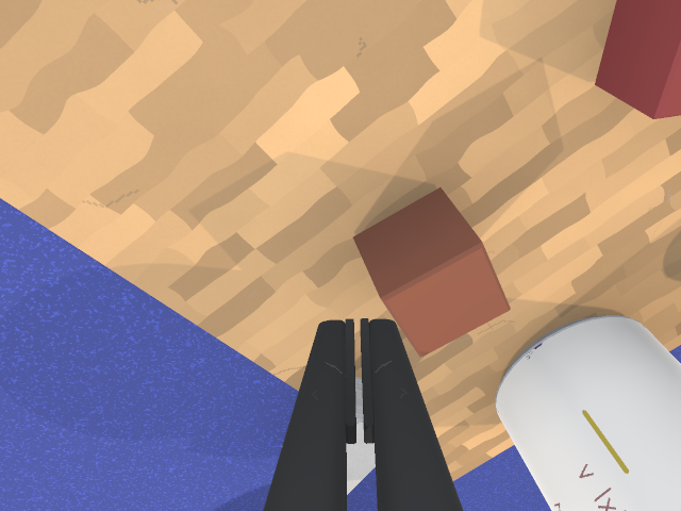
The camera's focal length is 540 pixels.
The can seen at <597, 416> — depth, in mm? 190 millimetres
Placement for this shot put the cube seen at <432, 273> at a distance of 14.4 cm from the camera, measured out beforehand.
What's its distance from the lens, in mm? 144 millimetres
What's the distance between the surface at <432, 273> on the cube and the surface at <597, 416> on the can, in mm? 96 millimetres
